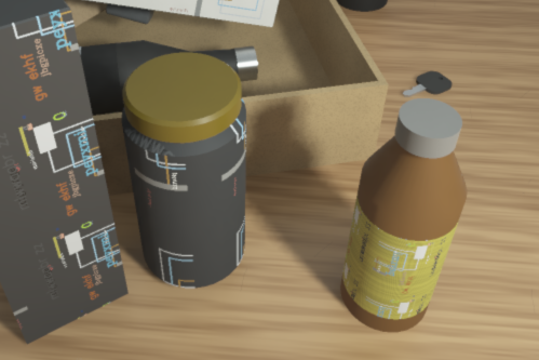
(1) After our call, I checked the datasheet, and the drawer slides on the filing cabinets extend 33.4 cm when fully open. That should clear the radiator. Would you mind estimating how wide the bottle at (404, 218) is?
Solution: 5.2 cm
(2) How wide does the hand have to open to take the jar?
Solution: 6.5 cm
